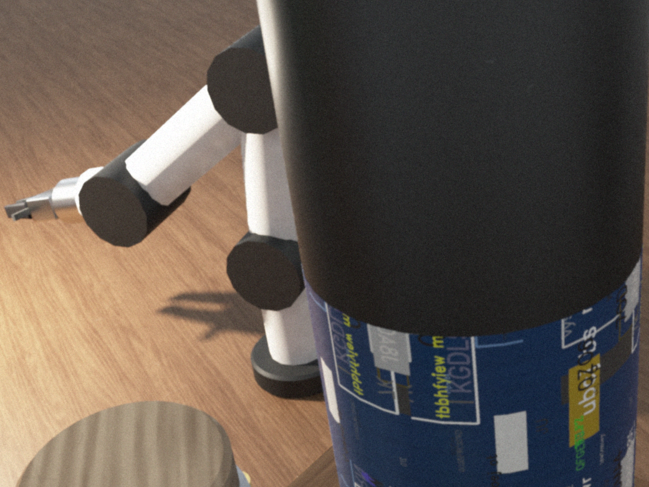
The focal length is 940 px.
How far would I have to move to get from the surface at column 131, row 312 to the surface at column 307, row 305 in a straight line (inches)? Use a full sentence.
The vector from the surface at column 131, row 312 to the surface at column 307, row 305 has a length of 15.3 inches.
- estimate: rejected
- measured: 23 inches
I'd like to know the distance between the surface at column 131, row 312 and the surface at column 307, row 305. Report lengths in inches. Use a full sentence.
The straight-line distance between the surface at column 131, row 312 and the surface at column 307, row 305 is 23 inches.
